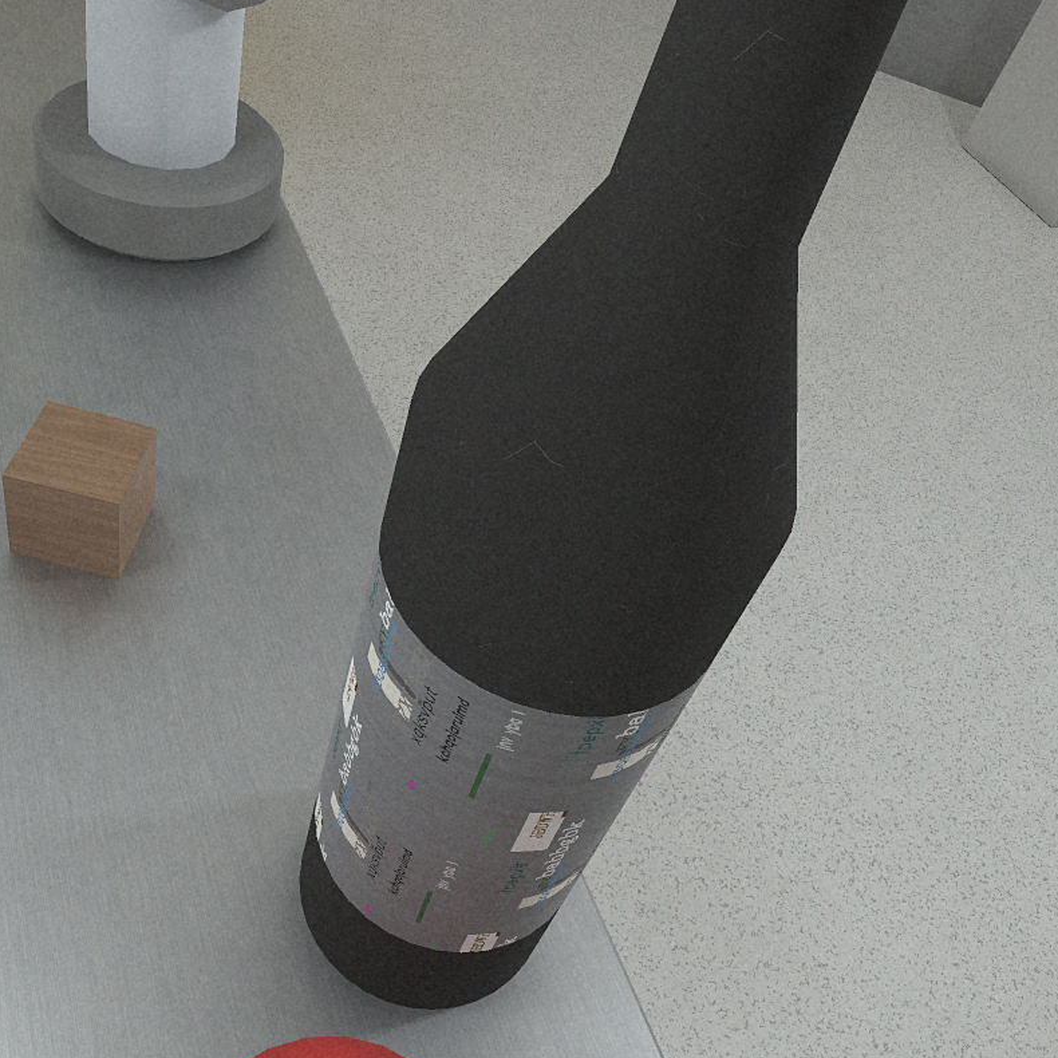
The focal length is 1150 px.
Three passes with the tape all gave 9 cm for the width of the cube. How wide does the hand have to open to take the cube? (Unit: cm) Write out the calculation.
Physical size = 9.0 cm (from the question)
There's nothing to calculate: the width is 9.0 cm.
